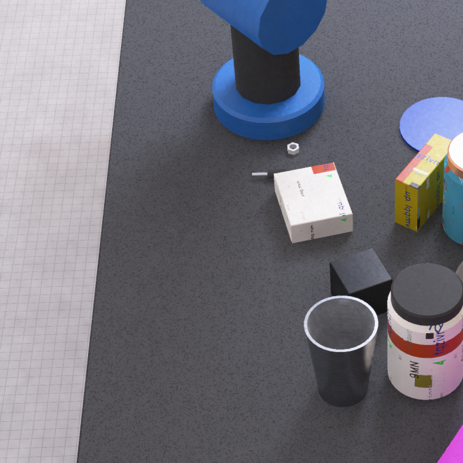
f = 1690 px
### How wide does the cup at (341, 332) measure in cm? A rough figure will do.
7 cm

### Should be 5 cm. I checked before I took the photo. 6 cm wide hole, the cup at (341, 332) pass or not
yep

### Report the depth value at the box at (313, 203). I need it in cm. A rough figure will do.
143 cm

